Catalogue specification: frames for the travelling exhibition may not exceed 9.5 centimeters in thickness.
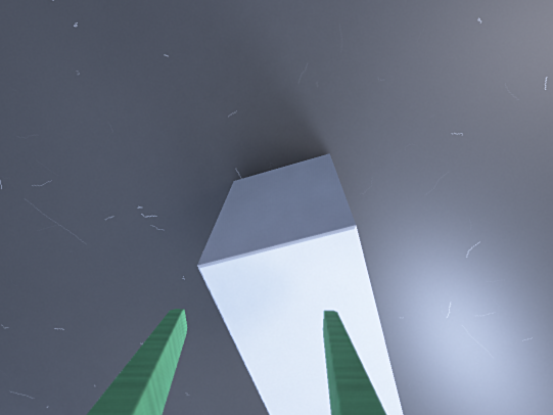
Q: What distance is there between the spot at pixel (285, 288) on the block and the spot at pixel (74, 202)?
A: Approximately 15.4 centimeters.
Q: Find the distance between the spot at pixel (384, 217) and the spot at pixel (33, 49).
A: Approximately 20.6 centimeters.
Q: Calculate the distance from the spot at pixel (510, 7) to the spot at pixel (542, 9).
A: Approximately 1.5 centimeters.
